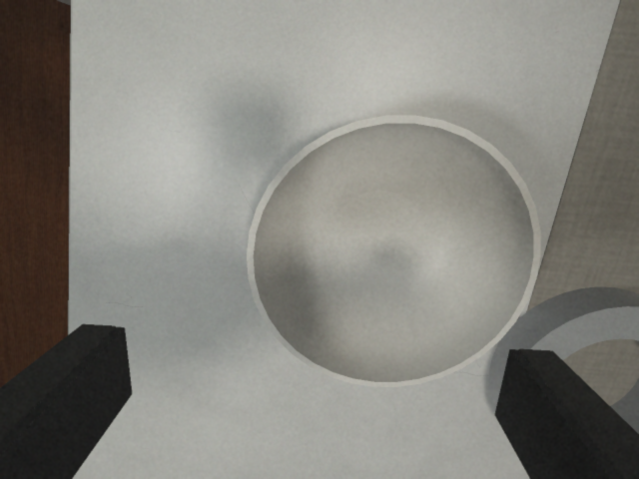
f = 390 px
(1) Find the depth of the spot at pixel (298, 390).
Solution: 10.2 inches
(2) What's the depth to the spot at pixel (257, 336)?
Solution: 9.7 inches
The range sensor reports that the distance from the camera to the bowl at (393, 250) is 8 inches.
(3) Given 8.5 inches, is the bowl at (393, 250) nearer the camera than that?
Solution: yes
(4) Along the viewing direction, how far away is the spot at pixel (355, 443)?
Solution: 9.8 inches
